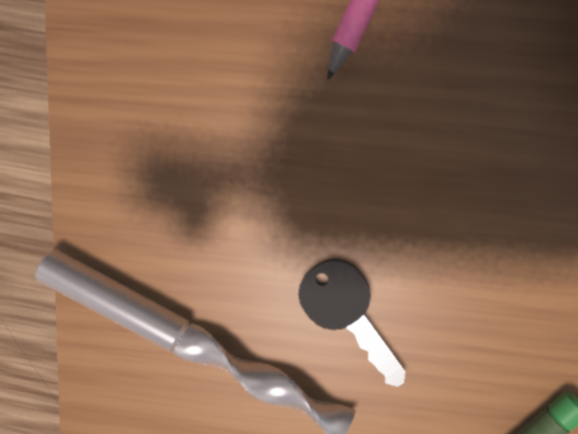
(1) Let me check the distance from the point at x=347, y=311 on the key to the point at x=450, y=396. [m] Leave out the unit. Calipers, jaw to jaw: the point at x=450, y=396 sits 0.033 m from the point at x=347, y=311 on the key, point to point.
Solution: 0.033
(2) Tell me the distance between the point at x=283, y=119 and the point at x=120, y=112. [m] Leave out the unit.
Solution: 0.037
